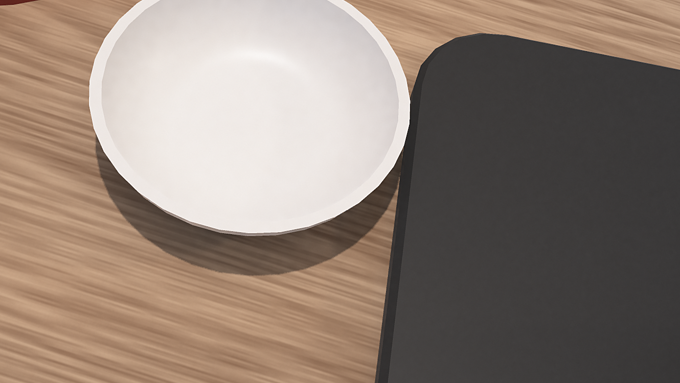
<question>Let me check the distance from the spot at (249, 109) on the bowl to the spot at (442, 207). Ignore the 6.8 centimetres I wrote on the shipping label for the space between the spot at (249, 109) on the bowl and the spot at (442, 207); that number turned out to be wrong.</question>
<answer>6 centimetres</answer>
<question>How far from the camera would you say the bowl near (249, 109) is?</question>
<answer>26.5 centimetres</answer>
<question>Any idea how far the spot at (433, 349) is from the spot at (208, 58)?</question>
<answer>10.4 centimetres</answer>
